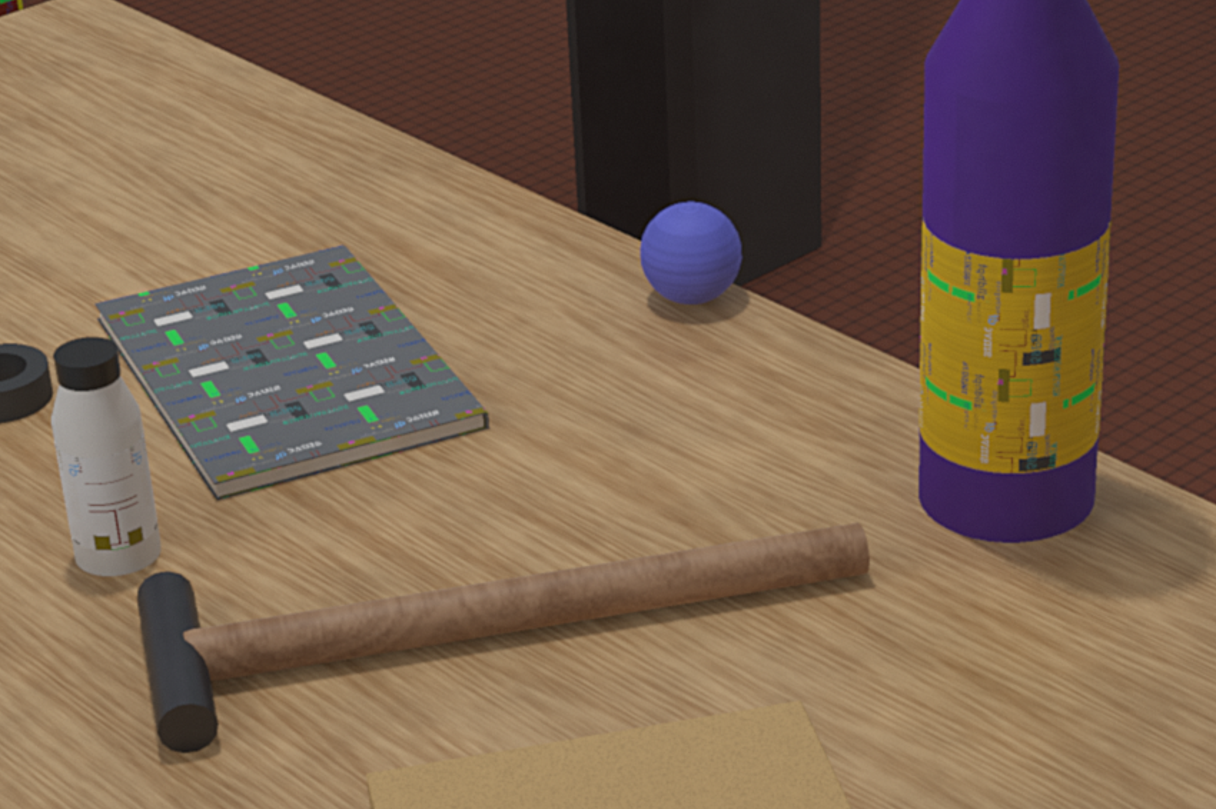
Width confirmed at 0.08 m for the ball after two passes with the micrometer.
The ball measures 0.08 m across.
